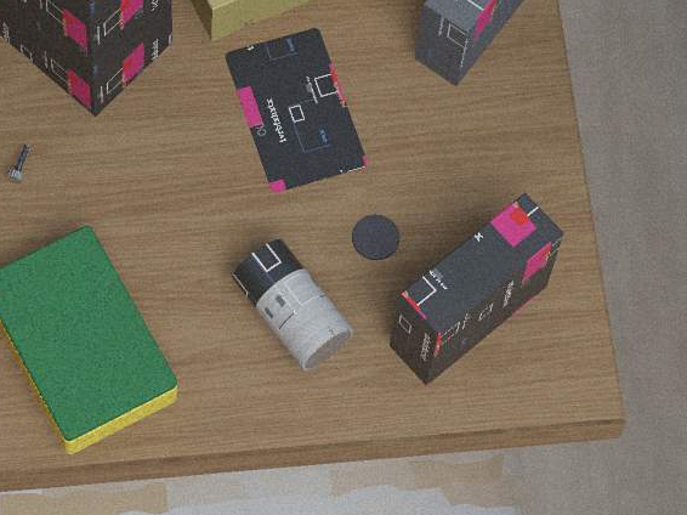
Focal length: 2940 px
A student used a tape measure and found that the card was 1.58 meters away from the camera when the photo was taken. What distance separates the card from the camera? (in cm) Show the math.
Depth ~ 158.0 cm (your figure)
Answer: 158.0 cm
